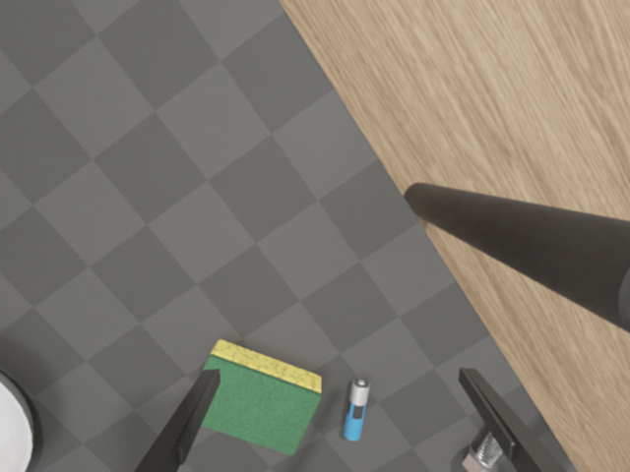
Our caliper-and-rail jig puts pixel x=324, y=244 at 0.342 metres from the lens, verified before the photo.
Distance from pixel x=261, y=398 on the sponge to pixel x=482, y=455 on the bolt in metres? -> Straight line: 0.265 metres.
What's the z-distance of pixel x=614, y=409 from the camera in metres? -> That's 1.398 metres.
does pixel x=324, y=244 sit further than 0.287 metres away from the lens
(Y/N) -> Y
